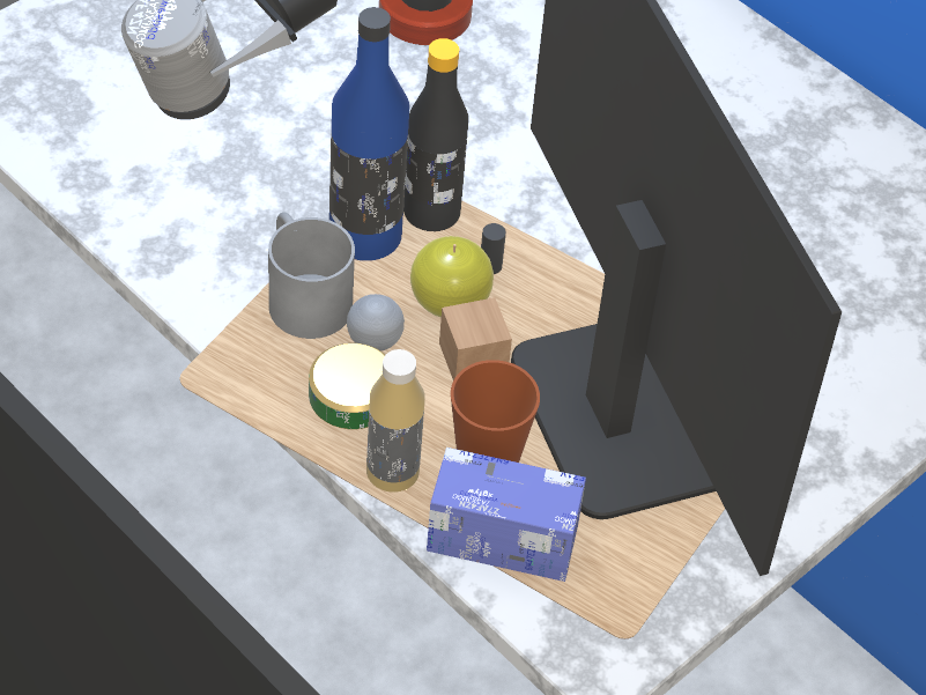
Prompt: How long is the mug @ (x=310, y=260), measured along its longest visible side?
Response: 0.12m.

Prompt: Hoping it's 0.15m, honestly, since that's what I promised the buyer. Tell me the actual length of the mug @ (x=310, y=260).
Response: 0.12m.

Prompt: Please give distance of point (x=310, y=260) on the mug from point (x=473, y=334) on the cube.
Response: 0.2m.

